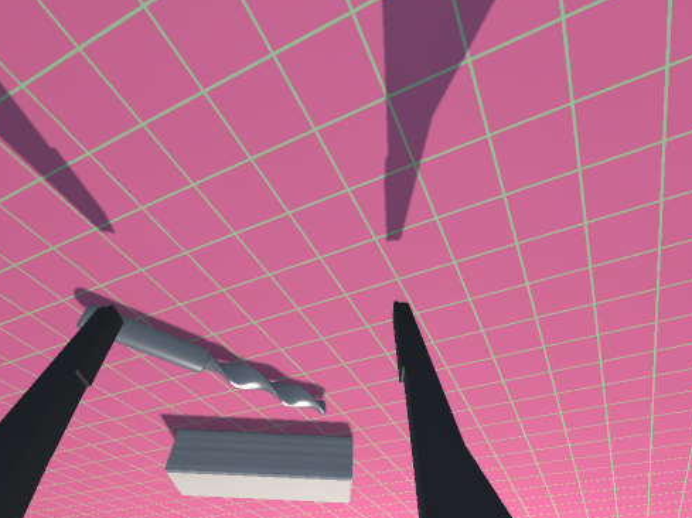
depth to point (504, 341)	18.2 cm.
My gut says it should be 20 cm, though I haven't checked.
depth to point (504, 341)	18.2 cm.
